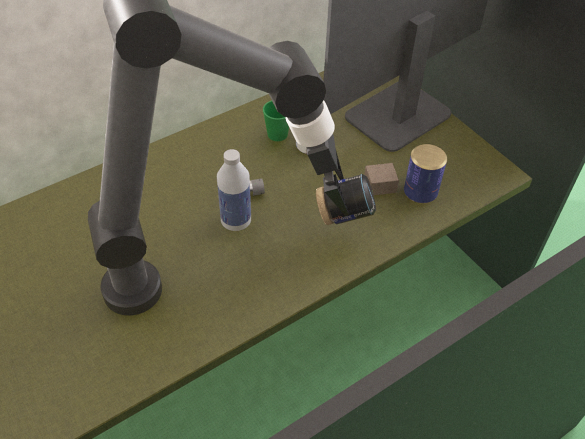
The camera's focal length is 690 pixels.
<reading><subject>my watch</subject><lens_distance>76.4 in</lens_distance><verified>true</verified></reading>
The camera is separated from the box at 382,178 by 57.6 in.
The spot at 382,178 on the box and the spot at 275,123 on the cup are 10.7 in apart.
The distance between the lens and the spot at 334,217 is 51.4 in.
